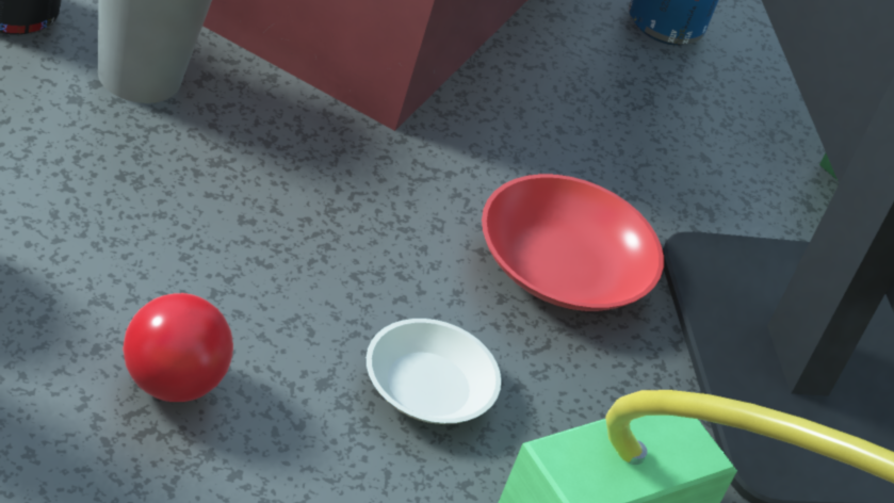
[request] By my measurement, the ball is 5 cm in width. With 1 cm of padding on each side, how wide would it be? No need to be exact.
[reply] That would be 7 cm.
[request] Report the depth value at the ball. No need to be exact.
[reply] It's 87 cm away.
